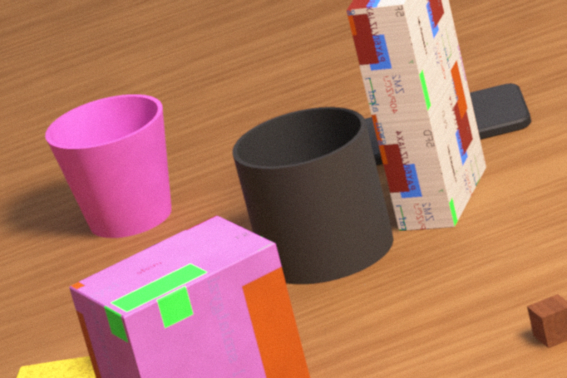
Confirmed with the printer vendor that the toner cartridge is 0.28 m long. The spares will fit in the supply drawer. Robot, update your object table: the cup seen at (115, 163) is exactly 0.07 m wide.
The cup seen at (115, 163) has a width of 0.07 m.
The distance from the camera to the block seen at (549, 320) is 1.79 m.
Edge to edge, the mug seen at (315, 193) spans 0.09 m.
